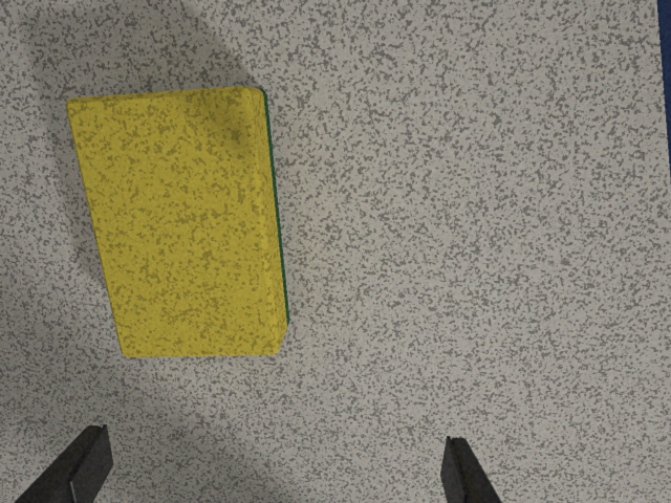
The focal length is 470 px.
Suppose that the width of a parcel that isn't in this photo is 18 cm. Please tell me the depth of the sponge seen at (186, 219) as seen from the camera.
Looks like 17.5 cm.
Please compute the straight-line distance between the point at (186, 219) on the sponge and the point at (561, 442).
I'd say 20.2 cm.
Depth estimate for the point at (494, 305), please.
About 20.7 cm from the camera.
